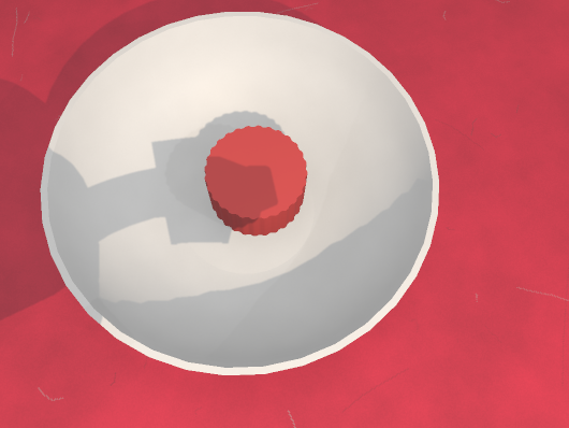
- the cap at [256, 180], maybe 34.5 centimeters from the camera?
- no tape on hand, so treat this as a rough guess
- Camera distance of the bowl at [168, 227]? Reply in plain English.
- It's roughly 27.6 centimeters from the lens.
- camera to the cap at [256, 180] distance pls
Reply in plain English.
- Looks like 26 centimeters.
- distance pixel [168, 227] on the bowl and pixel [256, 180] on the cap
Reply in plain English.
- Just about 5.6 centimeters.
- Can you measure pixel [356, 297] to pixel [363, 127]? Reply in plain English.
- Looks like 9.3 centimeters.
